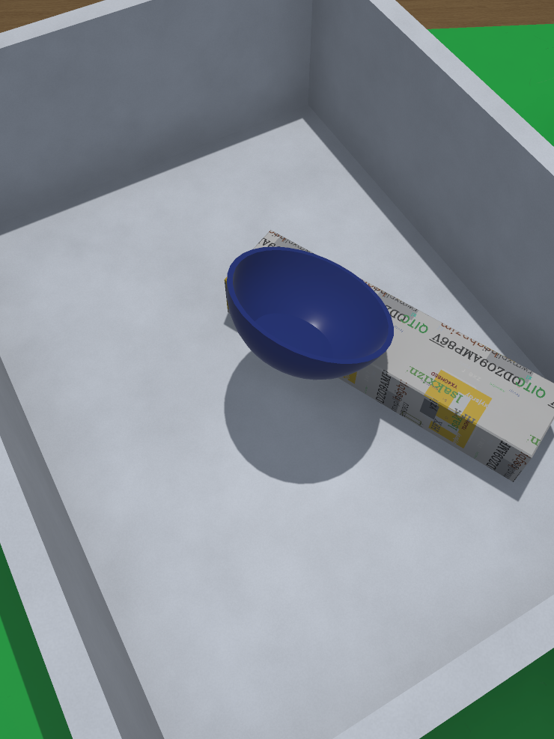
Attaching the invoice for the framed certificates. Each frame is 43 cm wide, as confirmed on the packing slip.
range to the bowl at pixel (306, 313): 39.5 cm.
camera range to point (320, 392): 41.4 cm.
